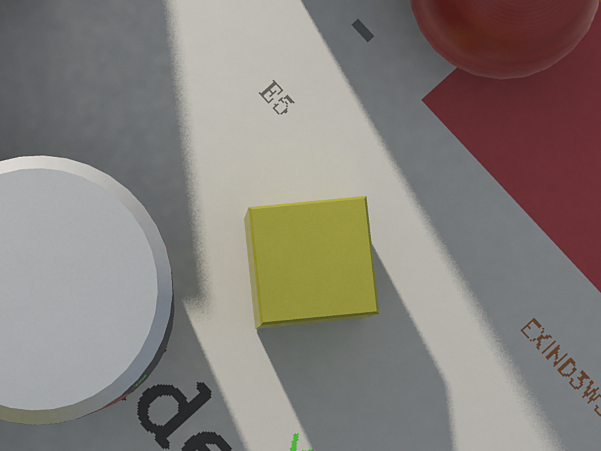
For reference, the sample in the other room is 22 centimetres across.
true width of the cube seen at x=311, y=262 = 4 centimetres
